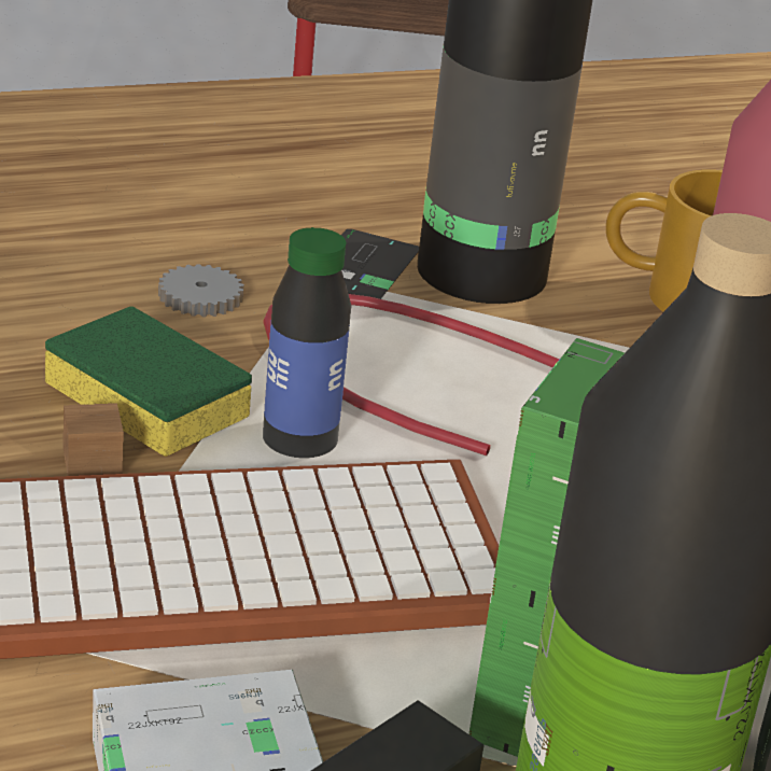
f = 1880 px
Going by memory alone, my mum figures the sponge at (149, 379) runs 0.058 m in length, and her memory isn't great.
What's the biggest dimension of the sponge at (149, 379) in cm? 10.9 cm
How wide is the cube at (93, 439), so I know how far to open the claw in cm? 3 cm
